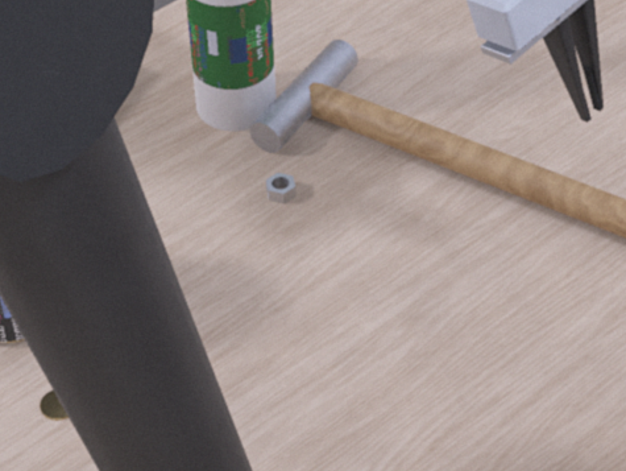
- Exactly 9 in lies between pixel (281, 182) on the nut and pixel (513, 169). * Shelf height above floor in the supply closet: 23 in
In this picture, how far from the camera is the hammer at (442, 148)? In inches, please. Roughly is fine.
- ~63 in
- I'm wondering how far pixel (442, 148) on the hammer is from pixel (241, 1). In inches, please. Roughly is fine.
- ~10 in
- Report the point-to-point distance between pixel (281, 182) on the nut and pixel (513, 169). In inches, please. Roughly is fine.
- 9 in
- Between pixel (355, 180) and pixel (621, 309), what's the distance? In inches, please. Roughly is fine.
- ~12 in
